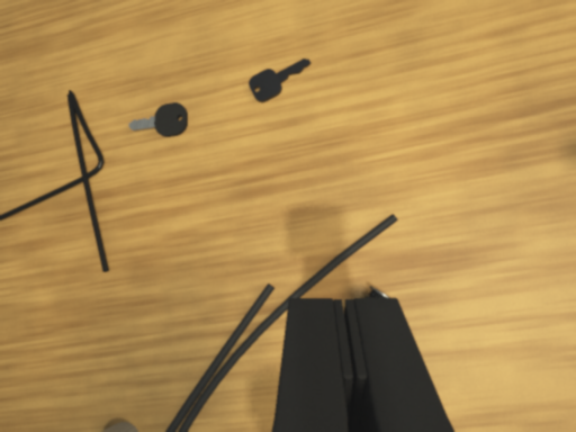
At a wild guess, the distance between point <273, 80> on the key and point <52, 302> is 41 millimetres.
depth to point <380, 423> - 63 millimetres
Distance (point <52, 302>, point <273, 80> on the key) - 211 millimetres
